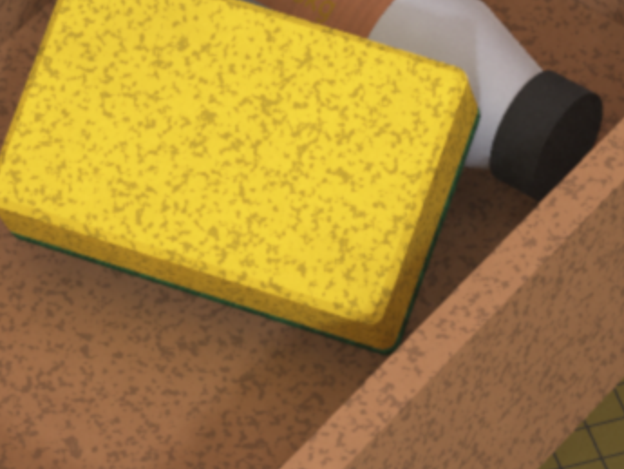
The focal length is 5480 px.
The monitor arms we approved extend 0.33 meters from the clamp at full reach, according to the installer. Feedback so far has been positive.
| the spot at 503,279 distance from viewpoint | 1.25 meters |
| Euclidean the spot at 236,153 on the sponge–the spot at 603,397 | 0.11 meters |
